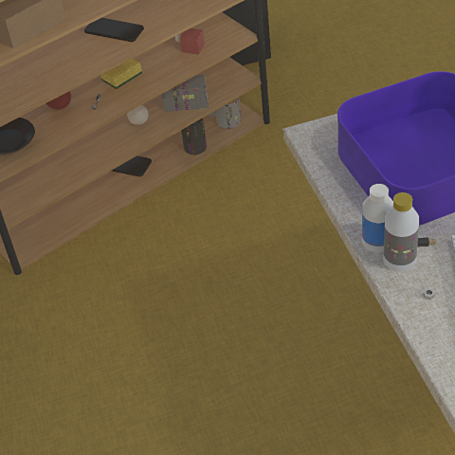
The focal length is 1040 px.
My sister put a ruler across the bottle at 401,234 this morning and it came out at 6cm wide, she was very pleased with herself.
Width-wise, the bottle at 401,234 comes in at 6cm.
